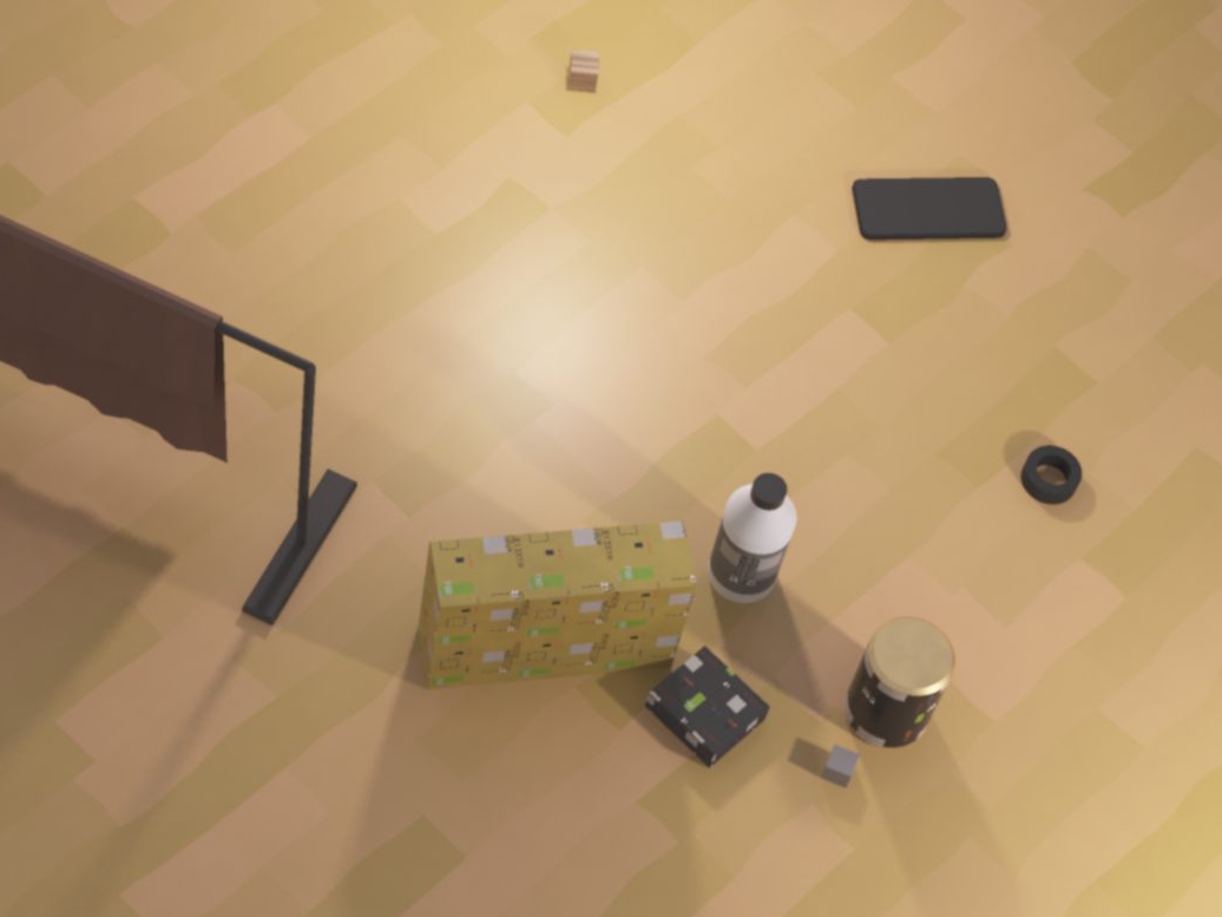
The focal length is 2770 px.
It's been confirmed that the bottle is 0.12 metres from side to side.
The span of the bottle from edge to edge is 0.12 metres.
